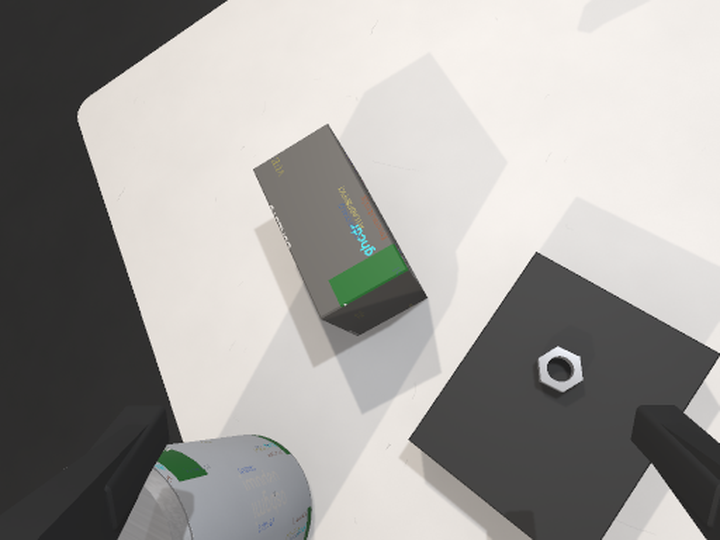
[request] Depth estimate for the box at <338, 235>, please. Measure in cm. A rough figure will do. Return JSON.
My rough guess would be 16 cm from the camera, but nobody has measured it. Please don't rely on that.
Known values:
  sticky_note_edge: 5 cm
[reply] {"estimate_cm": 22}
